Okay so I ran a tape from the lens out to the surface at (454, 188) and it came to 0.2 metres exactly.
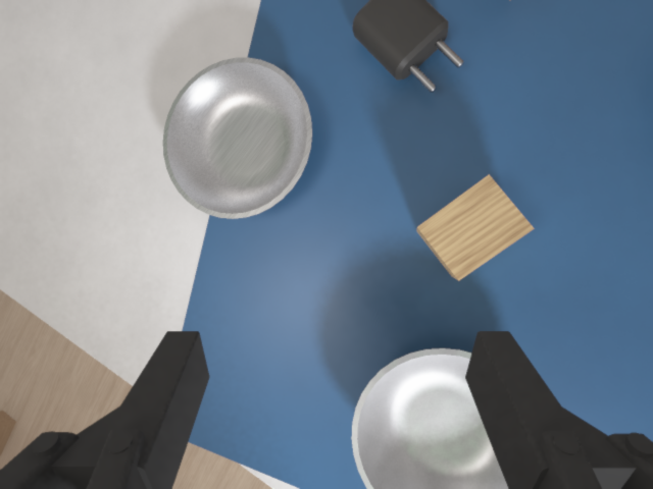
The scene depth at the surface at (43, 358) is 1.017 metres.
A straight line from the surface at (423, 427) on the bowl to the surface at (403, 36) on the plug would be 0.2 metres long.
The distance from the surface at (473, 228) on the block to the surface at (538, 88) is 0.088 metres.
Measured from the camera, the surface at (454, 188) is 0.2 metres away.
